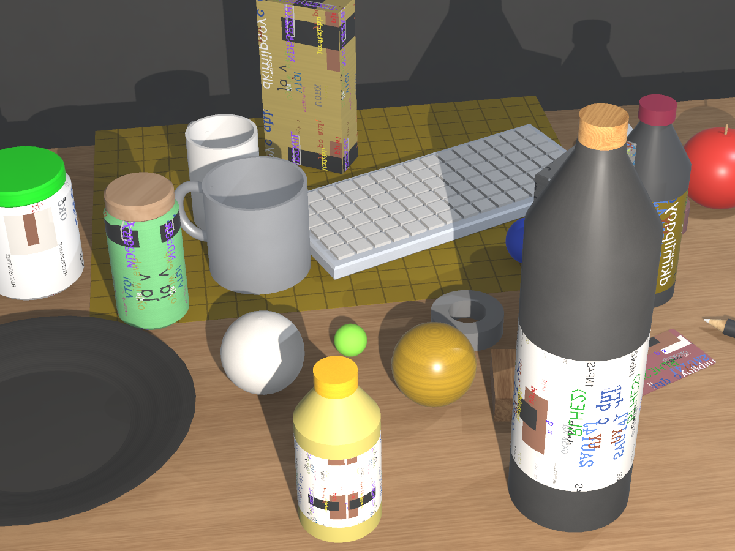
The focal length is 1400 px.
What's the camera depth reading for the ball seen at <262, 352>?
Approx. 107.7 cm.
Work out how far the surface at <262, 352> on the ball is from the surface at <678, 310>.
Approx. 37.3 cm.
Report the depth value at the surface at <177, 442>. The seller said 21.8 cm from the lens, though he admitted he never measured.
Approx. 104.2 cm.
